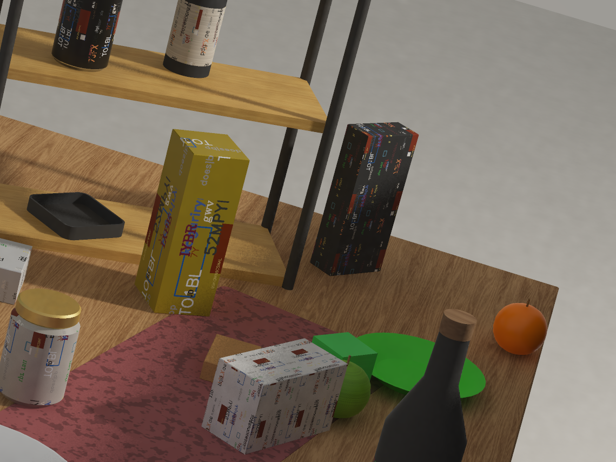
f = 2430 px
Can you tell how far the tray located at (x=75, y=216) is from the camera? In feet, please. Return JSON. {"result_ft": 9.5}
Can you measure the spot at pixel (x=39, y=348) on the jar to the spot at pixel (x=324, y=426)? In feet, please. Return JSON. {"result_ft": 1.1}
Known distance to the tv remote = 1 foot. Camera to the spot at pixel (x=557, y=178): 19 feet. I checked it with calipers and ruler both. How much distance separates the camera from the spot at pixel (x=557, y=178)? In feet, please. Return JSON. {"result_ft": 19}
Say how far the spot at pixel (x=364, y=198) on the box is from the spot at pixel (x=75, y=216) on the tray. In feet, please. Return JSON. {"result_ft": 1.2}
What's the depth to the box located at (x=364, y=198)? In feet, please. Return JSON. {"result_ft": 10}
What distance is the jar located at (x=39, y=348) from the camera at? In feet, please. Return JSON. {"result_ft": 8.2}
